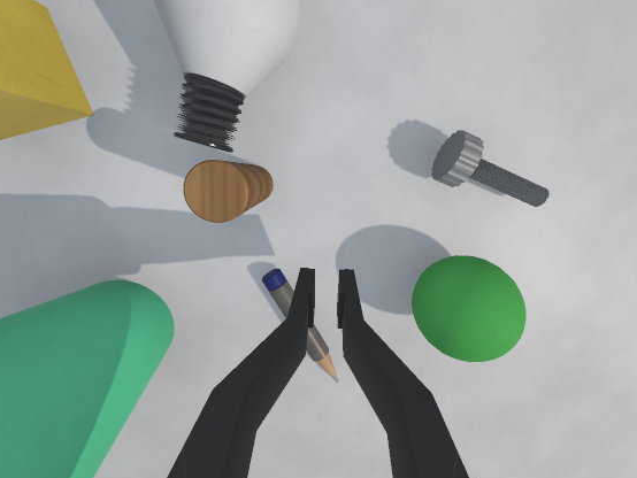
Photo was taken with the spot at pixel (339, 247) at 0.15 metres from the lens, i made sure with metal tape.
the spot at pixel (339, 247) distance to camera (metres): 0.15
